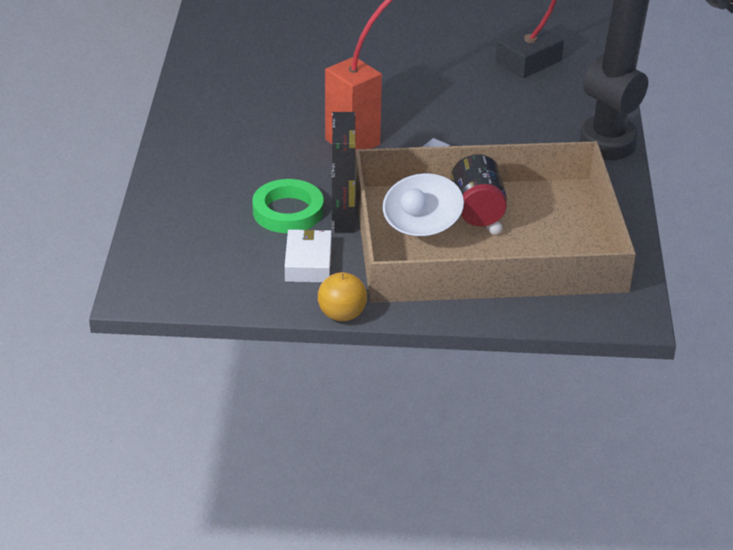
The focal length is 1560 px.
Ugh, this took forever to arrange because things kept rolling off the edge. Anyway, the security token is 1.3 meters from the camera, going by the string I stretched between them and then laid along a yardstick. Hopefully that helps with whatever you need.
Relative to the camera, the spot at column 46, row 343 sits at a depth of 3.6 meters.
